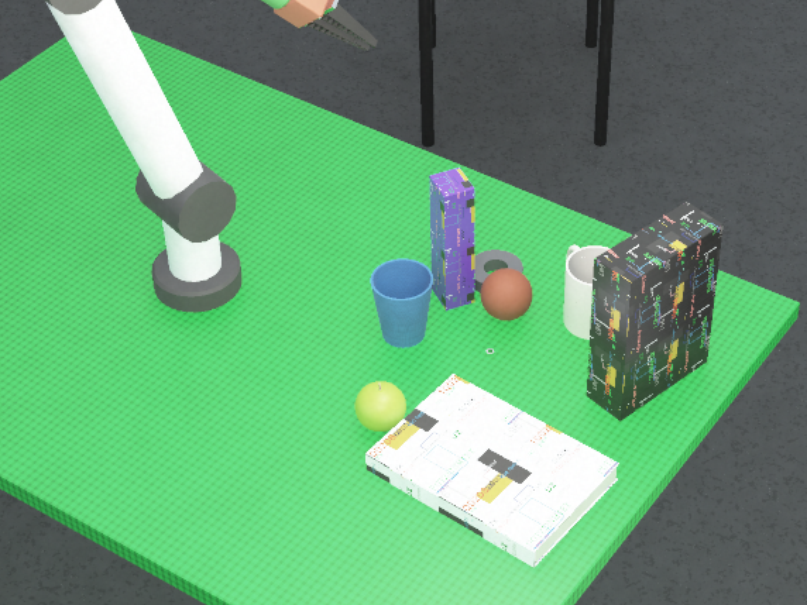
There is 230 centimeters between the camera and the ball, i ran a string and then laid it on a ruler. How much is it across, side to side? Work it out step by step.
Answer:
Depth = 230.0 cm (your figure)
Edge pixels: (481, 294), (532, 294)
Size in the image = 532 - 481 = 51 px
Focal length ≈ 1830 px
True size = depth · size in the image / focal length = 230.0 · 51 / 1830 = 6.4 cm
